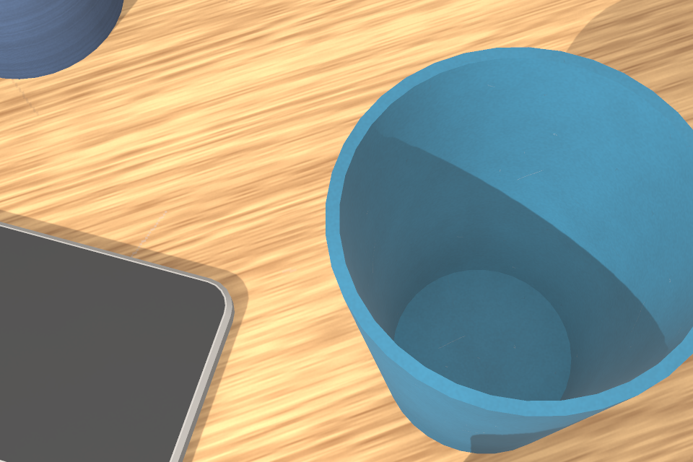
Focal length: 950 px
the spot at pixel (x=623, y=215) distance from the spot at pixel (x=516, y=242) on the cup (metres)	0.047
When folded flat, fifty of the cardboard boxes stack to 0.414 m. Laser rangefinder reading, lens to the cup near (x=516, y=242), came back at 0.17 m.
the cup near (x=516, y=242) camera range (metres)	0.17
